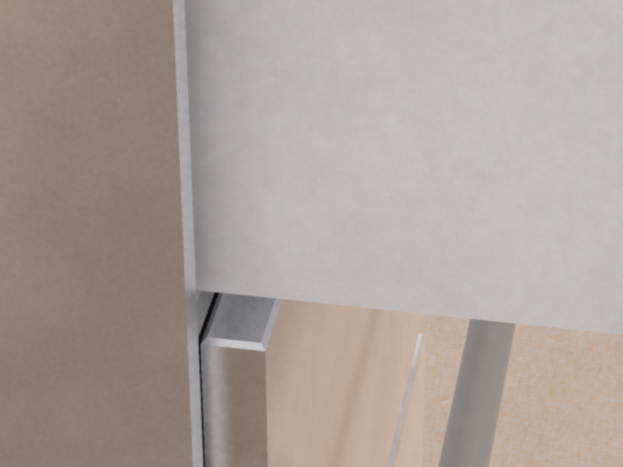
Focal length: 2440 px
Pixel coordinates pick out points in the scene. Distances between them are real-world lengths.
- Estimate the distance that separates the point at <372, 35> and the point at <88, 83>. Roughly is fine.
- 5 centimetres
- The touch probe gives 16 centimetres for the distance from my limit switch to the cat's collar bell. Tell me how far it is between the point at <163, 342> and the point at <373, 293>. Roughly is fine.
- Roughly 4 centimetres.
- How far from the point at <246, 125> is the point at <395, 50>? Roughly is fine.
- Around 3 centimetres, point to point.
